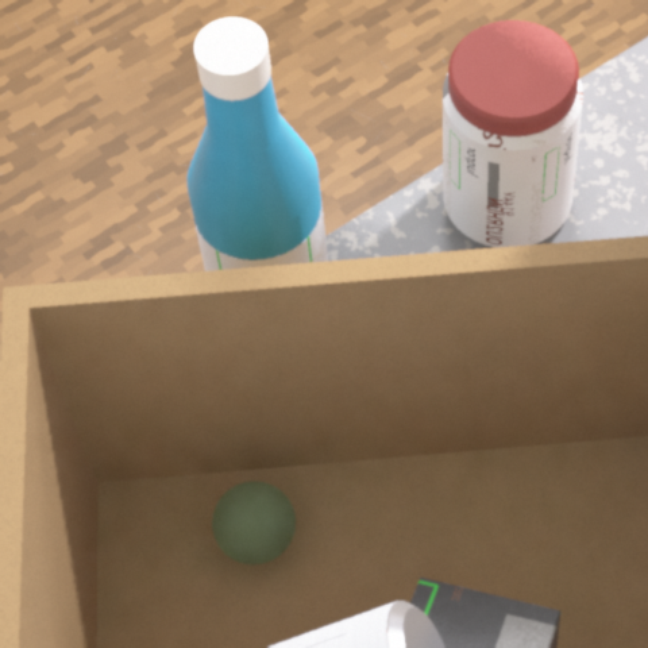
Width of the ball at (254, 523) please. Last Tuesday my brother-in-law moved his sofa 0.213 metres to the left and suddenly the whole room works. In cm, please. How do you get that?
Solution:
Depth ~ 83.7 cm
Endpoints: (212, 523), (294, 523)
Size in the image = 294 - 212 = 82 px
Focal length ~ 1780 px
Real size = depth * size in the image / focal length = 83.7 * 82 / 1780 = 3.9 cm
